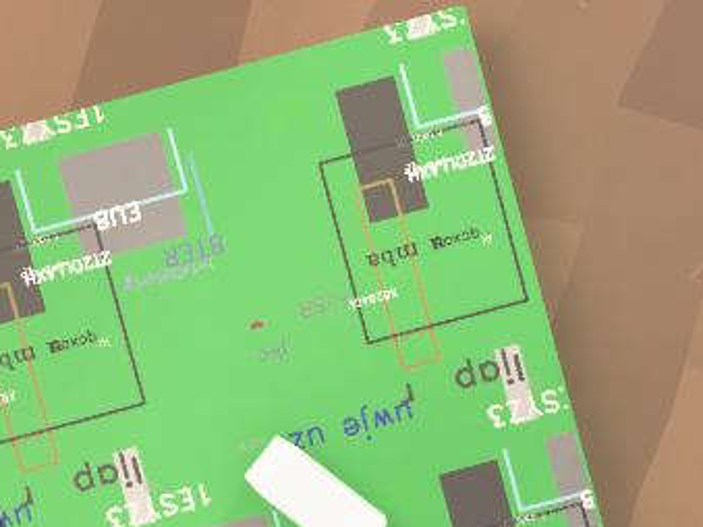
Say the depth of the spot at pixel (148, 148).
22.8cm

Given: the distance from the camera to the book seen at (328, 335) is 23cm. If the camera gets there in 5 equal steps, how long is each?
4.6cm

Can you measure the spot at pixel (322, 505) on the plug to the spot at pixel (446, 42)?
11.4cm

